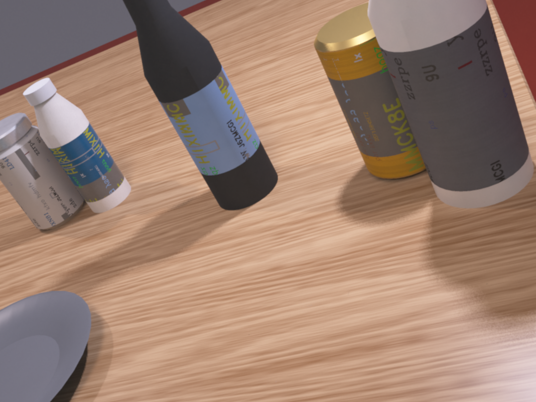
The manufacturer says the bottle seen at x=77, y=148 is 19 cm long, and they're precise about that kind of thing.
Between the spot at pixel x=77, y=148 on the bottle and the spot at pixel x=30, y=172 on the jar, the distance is 8 cm.
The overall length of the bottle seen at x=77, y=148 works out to 19 cm.
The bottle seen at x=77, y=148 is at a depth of 87 cm.
